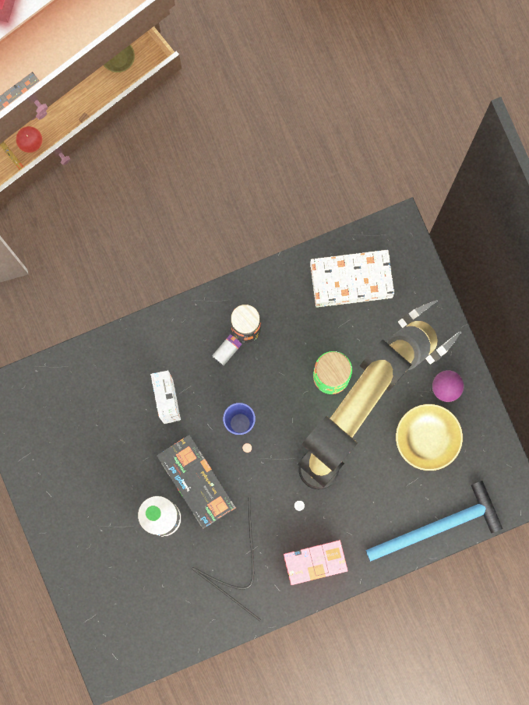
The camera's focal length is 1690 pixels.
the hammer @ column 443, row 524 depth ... 3.55m
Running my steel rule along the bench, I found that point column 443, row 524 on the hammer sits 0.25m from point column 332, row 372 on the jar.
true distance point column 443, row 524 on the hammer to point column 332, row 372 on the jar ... 0.25m
